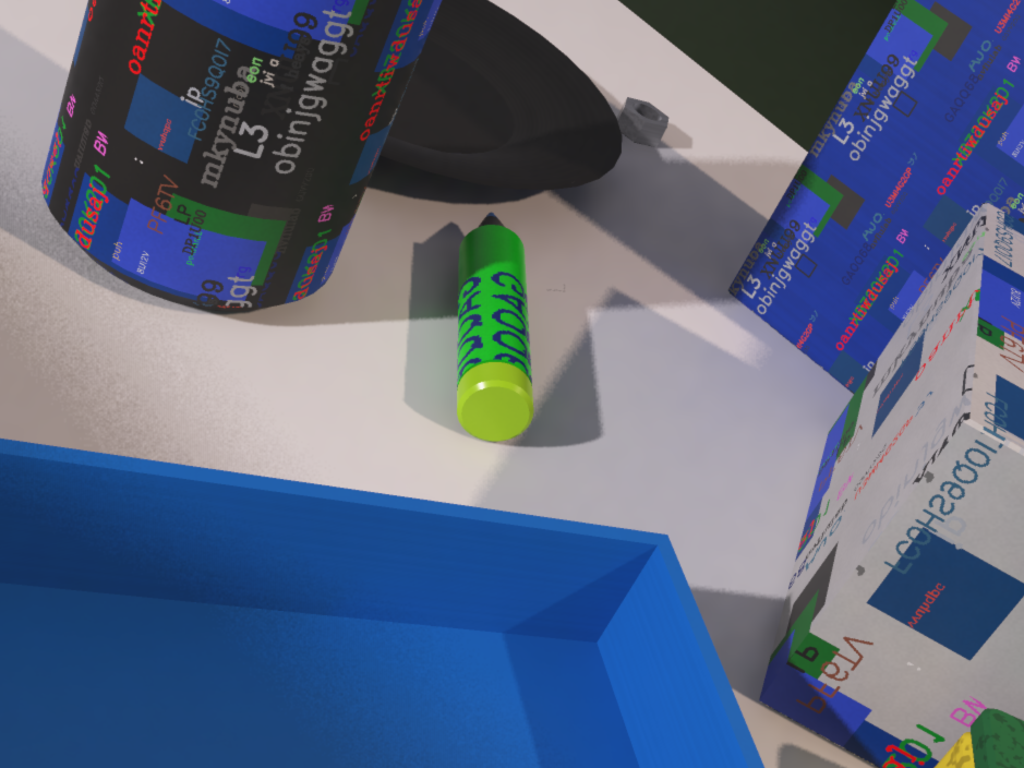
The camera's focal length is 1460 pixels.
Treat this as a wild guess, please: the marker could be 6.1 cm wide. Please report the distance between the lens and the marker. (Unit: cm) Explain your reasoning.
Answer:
Physical size: about 1.6 cm
Edges: (458, 327), (528, 327)
Apparent size = 528 - 458 = 70 px
Depth = focal length * physical size / apparent size = 1460 * 1.6 / 70 = 33.4 cm
